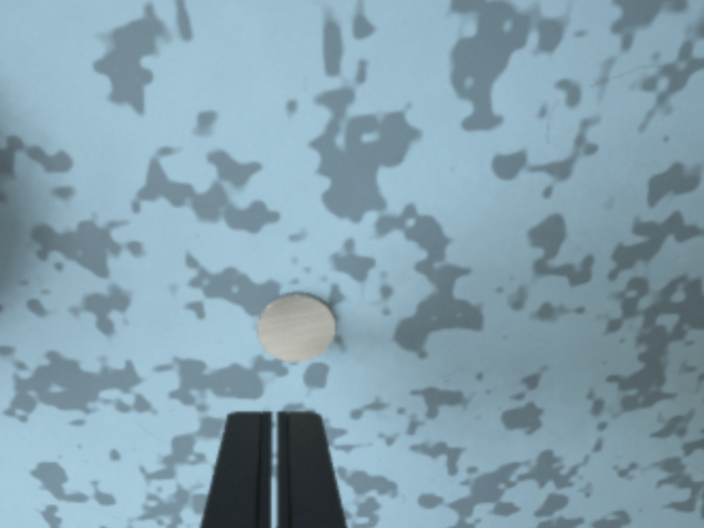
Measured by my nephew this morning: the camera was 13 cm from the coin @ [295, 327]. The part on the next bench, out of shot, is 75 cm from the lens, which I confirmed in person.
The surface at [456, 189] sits 12.3 cm from the camera.
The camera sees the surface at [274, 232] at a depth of 12.1 cm.
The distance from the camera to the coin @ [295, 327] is 13 cm.
